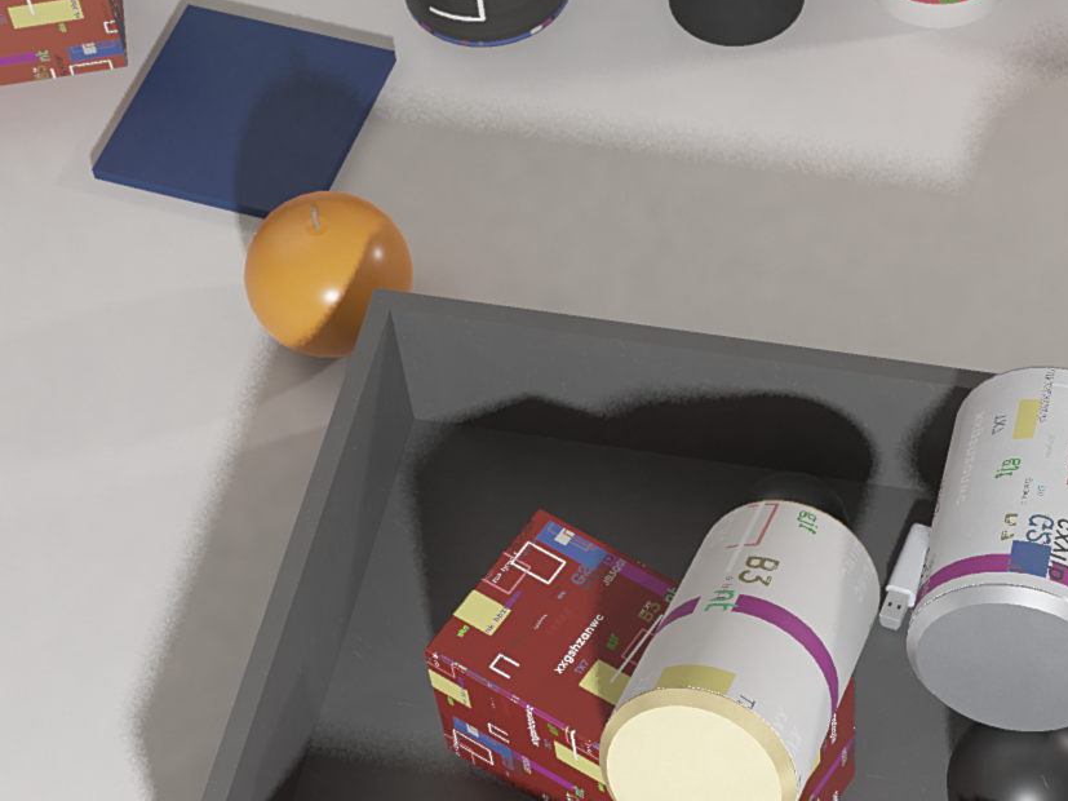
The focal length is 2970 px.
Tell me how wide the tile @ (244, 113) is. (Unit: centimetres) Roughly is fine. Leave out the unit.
10
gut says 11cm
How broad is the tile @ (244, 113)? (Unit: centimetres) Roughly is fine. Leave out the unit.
10
